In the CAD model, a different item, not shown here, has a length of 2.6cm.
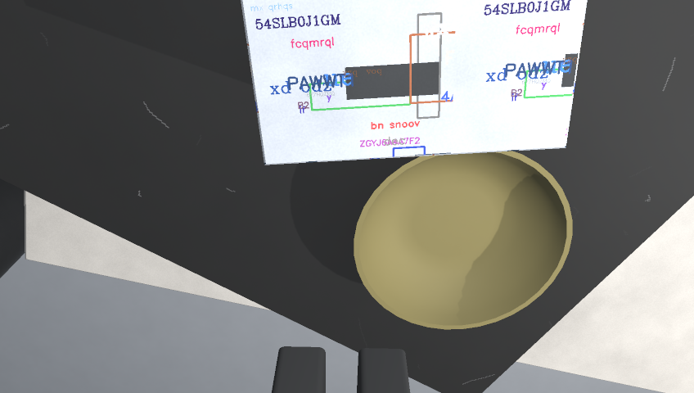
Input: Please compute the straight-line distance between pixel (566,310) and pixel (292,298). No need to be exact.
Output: About 18cm
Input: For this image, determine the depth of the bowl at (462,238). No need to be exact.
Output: About 32cm
